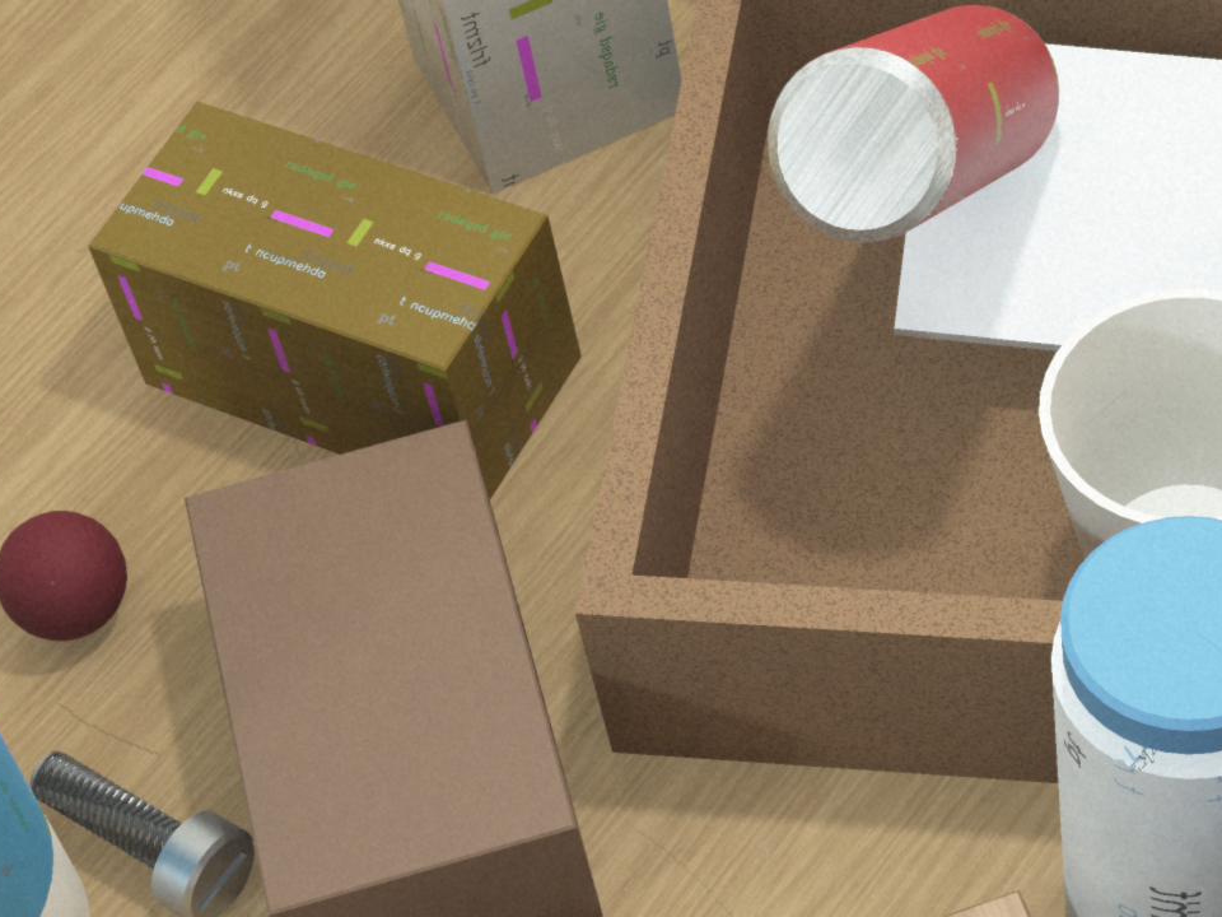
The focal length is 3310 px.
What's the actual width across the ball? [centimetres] roughly 3.9 cm
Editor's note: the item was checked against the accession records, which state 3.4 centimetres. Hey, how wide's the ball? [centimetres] 3.4 cm
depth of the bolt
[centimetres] roughly 82.4 cm
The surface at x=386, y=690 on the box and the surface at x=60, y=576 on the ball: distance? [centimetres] roughly 10.7 cm
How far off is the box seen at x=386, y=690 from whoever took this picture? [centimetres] roughly 82 cm
